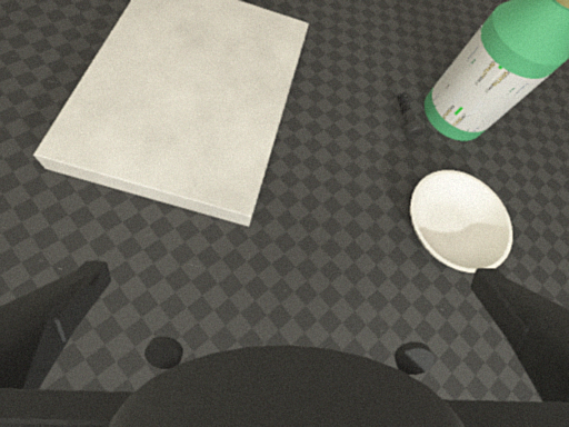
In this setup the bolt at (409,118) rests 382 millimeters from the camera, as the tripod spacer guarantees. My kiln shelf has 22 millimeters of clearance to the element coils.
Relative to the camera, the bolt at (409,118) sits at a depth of 382 millimeters.
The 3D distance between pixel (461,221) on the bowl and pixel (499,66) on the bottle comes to 145 millimeters.
